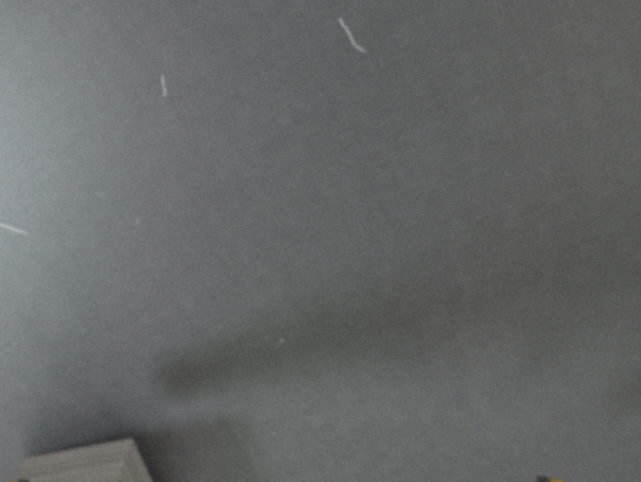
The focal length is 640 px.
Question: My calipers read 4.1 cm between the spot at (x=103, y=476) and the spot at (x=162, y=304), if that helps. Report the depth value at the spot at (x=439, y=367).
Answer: 14 cm.

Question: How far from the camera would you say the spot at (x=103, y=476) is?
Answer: 13.7 cm.

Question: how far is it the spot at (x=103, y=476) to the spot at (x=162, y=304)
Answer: 4.1 cm.

